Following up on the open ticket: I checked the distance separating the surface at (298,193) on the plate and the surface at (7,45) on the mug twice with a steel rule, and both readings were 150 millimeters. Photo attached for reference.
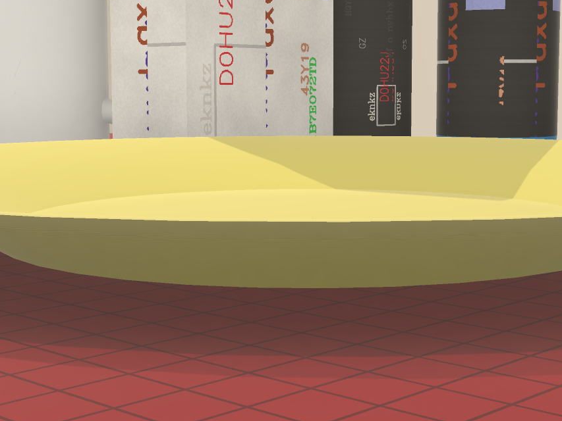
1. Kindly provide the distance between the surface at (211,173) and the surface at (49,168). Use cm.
It comes to 4.1cm.
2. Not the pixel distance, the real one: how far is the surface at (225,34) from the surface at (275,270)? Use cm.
It comes to 19.4cm.
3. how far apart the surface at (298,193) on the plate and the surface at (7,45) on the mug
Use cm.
It's 15cm.
